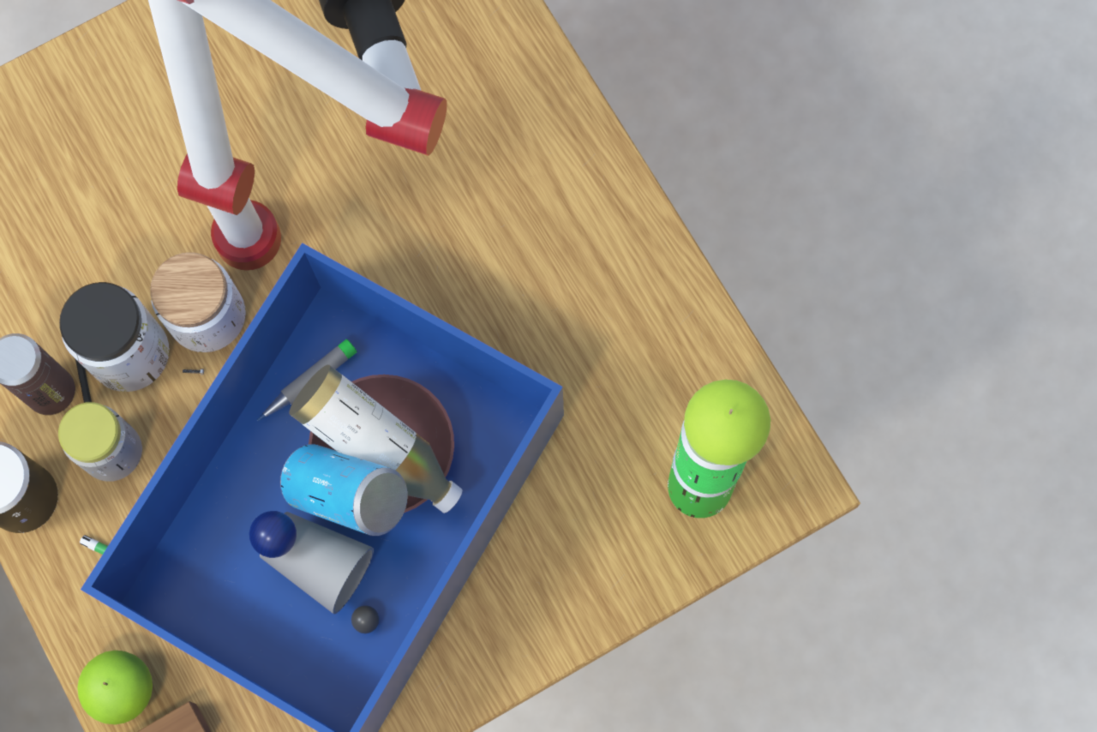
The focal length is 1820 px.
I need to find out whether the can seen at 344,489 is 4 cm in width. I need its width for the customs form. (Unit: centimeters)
The can seen at 344,489 has a width of 6 cm.
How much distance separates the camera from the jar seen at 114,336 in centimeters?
The distance between the lens and the jar seen at 114,336 is 179 cm.
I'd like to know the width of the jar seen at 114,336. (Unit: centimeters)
In reality, the jar seen at 114,336 is 8 cm wide.
